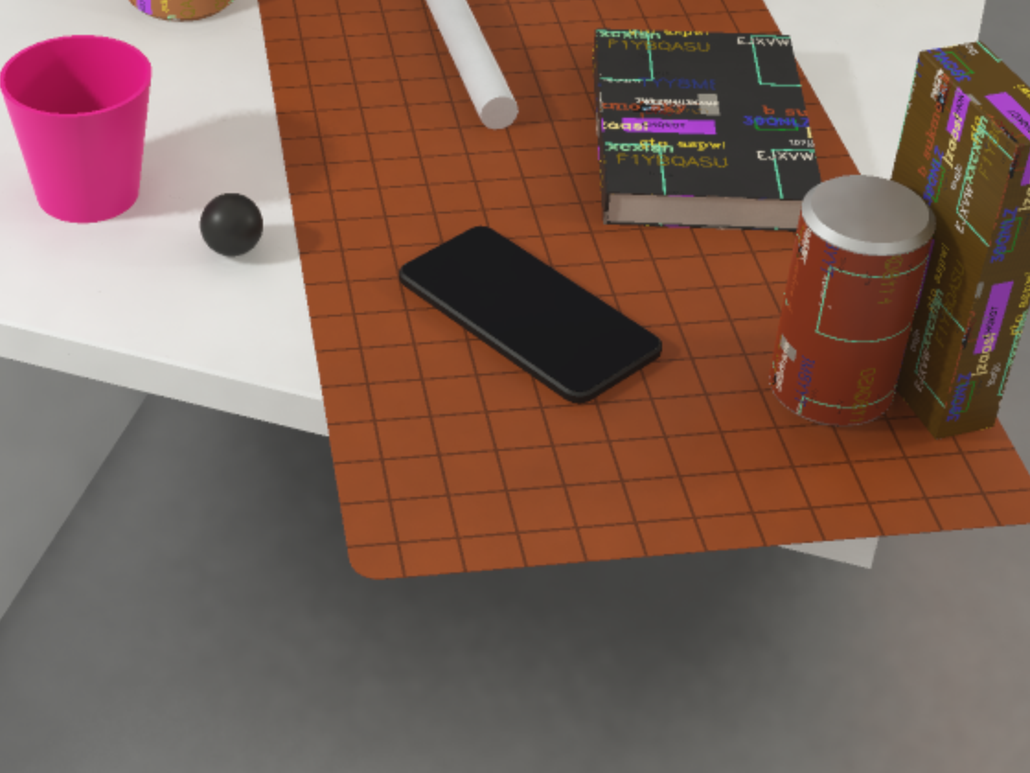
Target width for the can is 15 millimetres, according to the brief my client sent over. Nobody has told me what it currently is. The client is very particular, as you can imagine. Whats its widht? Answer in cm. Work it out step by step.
Depth ≈ 97.4 cm
Edges: (787, 285), (912, 316)
Size in the image = √((912 − 787)² + (316 − 285)²) = 129 px
Focal length ≈ 1910 px
True size = depth × size in the image / focal length = 97.4 × 129 / 1910 = 6.6 cm
